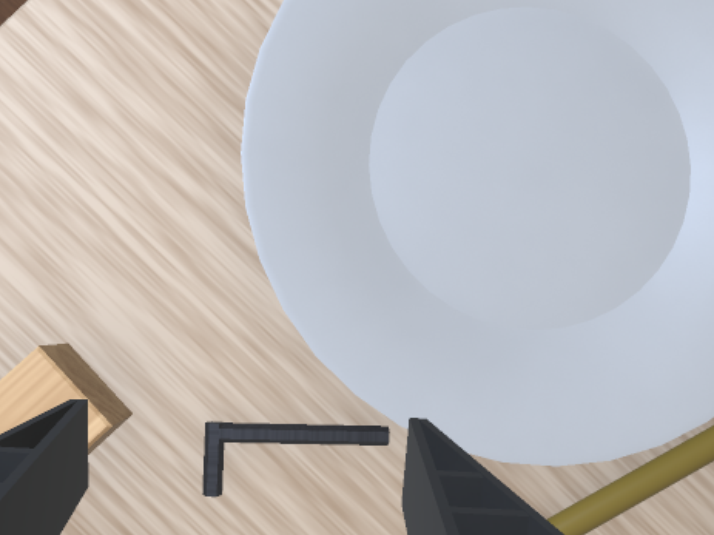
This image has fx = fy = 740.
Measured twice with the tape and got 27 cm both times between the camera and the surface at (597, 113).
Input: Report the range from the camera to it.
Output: 27 cm from the camera.
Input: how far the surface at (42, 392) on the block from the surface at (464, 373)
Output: Straight line: 13.3 cm.
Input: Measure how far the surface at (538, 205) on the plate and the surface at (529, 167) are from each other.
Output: 1.4 cm
